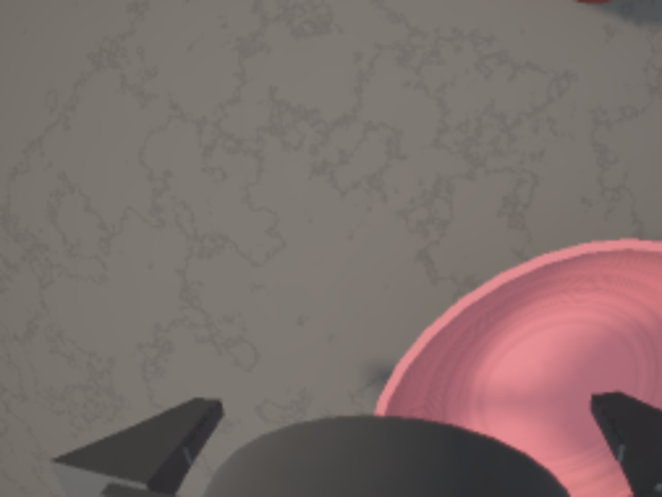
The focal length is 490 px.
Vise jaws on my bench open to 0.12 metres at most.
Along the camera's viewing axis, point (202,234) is 0.19 metres out.
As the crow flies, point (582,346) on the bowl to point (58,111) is 0.243 metres.
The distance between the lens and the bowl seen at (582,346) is 0.175 metres.
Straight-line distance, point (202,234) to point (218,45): 0.073 metres.
